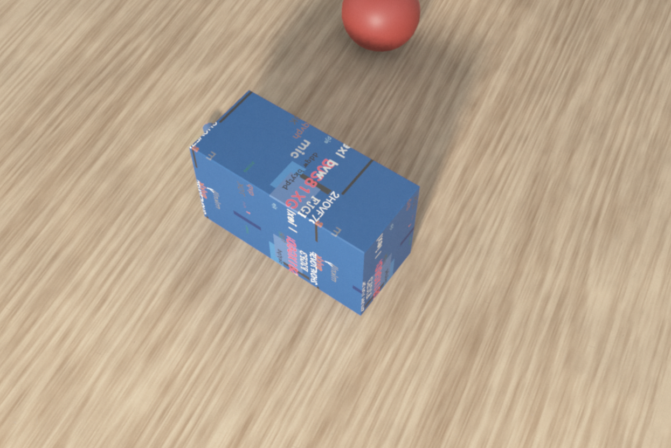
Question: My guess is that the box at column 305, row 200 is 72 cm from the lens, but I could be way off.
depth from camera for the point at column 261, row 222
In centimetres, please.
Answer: 62.5 cm

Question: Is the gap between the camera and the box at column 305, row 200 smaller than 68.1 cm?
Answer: yes

